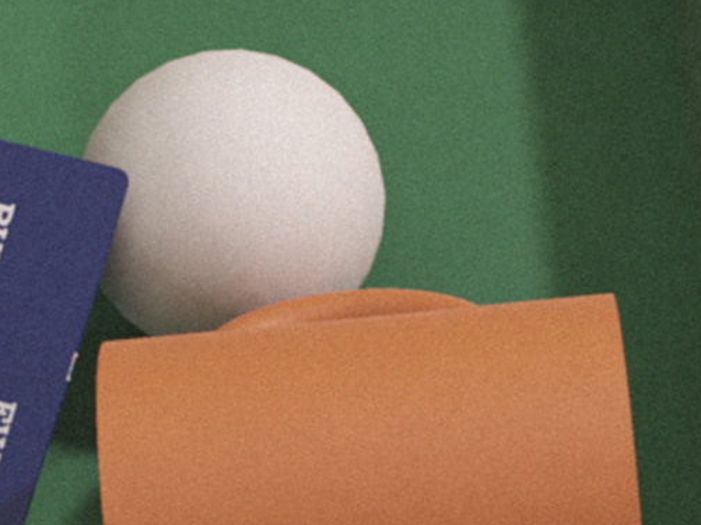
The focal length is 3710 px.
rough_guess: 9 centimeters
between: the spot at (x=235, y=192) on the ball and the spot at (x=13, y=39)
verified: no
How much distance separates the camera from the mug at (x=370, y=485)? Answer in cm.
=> 69
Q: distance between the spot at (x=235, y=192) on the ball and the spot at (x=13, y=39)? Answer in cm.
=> 10.7
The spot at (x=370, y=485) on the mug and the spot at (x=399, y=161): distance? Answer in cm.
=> 16.9
